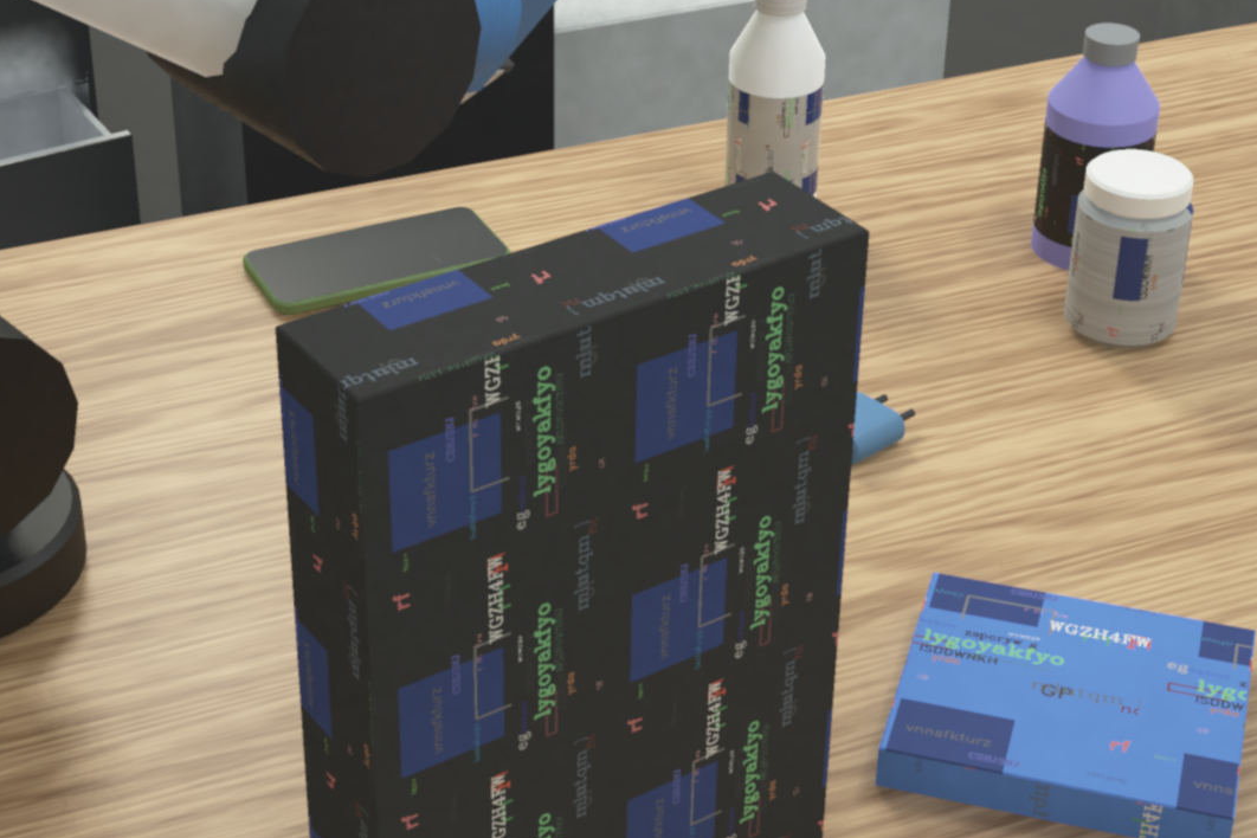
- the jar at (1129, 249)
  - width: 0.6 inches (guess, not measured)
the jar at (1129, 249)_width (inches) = 2.4
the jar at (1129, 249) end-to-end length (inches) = 4.2
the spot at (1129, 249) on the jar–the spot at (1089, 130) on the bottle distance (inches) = 3.8
